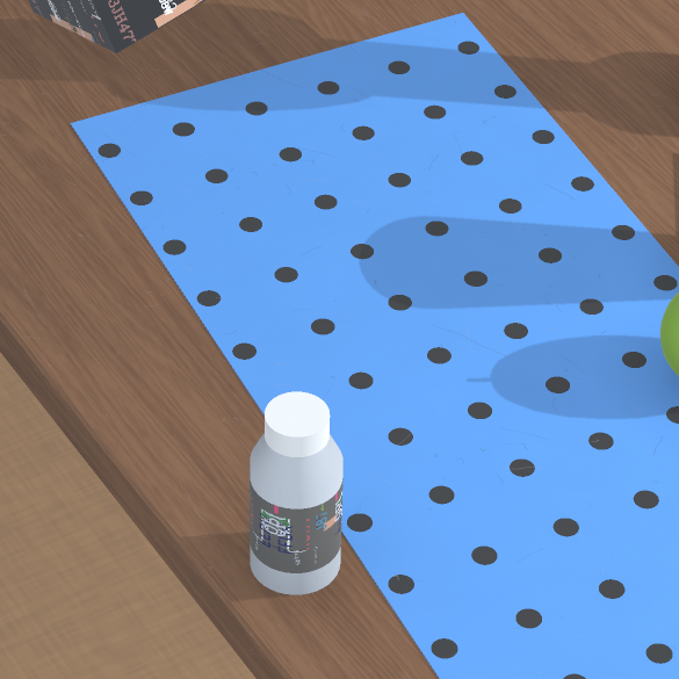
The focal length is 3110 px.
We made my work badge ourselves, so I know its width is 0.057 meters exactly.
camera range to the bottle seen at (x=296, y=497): 1.43 meters
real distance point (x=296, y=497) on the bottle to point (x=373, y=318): 0.21 meters
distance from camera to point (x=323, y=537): 1.45 meters
